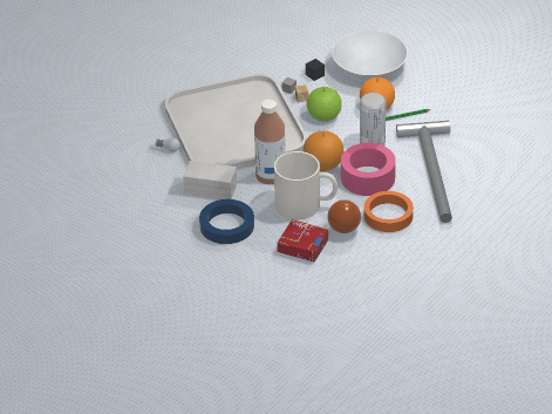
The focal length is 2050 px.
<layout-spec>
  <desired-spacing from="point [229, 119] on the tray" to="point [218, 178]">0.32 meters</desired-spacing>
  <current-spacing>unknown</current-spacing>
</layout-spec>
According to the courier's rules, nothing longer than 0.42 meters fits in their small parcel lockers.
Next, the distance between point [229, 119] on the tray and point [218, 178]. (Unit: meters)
Measured point to point, point [229, 119] on the tray and point [218, 178] are 0.25 meters apart.

